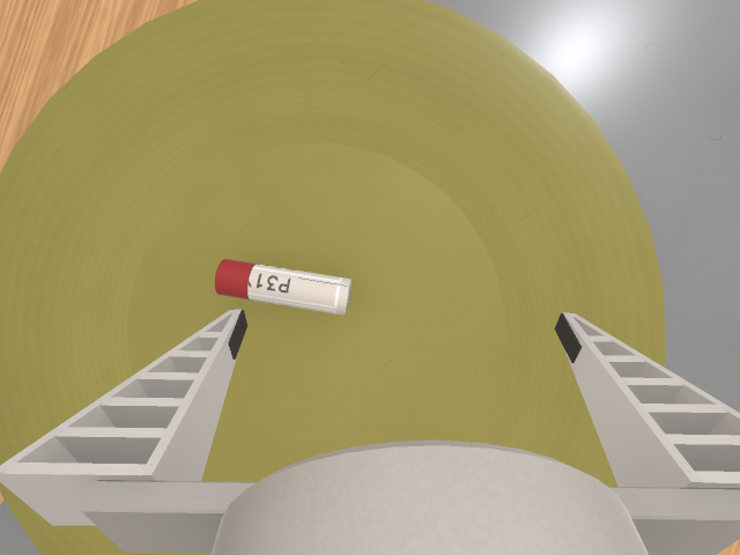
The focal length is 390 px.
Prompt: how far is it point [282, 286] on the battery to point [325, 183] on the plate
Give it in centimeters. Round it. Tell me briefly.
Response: About 5 cm apart.

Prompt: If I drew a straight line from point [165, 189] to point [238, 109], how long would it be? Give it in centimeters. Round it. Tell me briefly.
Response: Around 4 cm, point to point.

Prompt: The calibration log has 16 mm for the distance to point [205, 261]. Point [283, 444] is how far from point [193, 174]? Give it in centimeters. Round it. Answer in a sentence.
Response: The distance is about 12 cm.

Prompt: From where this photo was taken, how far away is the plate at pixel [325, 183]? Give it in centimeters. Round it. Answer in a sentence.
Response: It's 16 cm away.

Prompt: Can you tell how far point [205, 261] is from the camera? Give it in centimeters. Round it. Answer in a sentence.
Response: I think there's been a mix-up: it looks like 16 cm, not 16 mm.

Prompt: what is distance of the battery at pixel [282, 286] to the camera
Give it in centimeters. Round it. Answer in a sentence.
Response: I'd say 14 cm.

